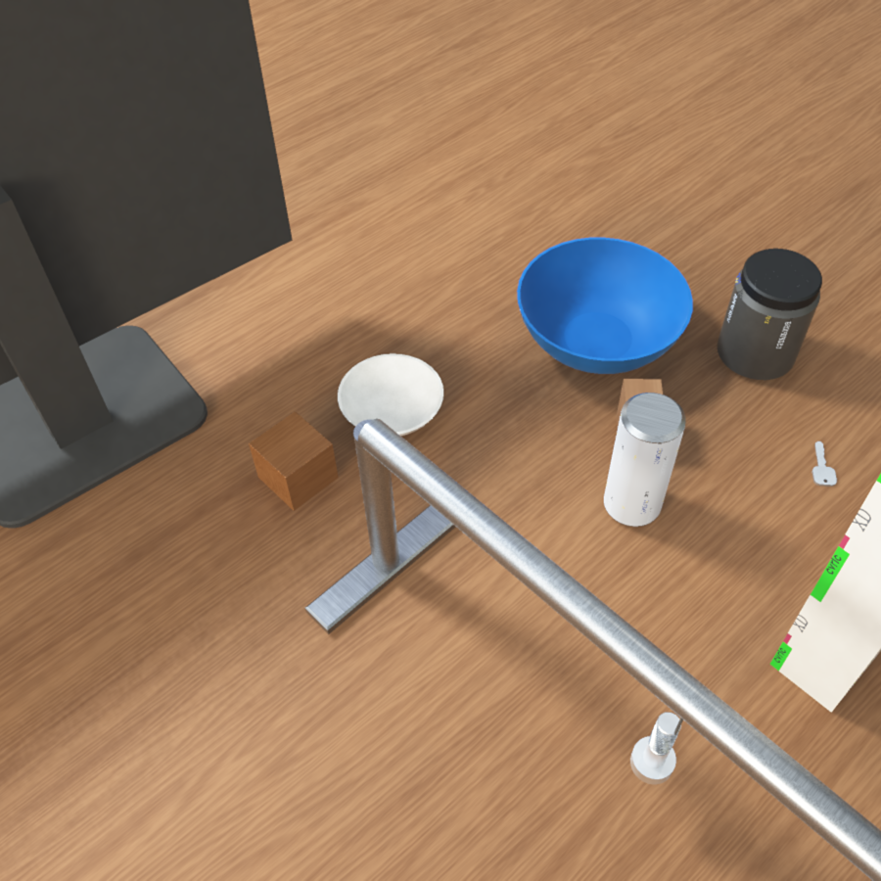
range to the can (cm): 80.9
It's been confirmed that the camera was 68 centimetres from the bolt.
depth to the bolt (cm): 68
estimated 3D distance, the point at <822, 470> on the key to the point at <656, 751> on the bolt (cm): 39.6
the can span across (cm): 5.2
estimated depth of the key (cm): 95.5
